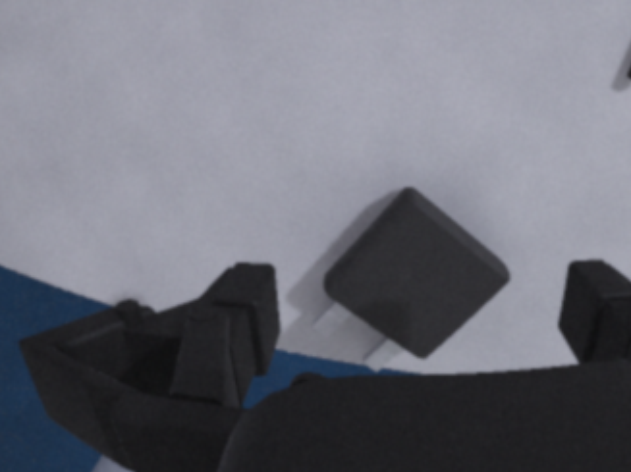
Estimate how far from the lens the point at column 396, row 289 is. ~14.2 cm.
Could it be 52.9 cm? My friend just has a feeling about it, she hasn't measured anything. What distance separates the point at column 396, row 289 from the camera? ~14.2 cm.
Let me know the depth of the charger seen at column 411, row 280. ~14 cm.
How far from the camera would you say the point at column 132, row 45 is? ~13.7 cm.
